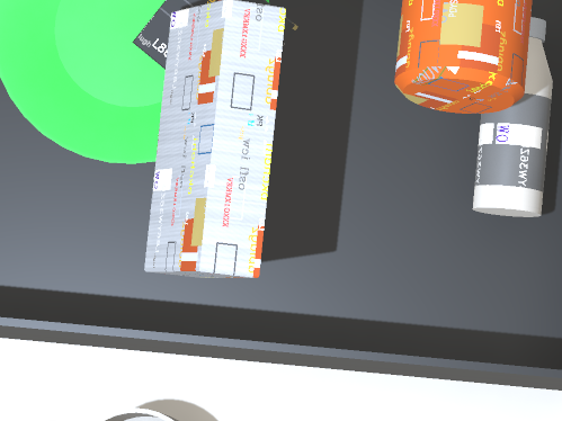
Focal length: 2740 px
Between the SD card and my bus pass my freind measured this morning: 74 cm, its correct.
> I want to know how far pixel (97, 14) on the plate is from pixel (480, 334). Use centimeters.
33 cm.
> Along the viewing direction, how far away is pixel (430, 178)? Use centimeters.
183 cm.
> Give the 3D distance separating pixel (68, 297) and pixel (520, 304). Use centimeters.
30 cm.
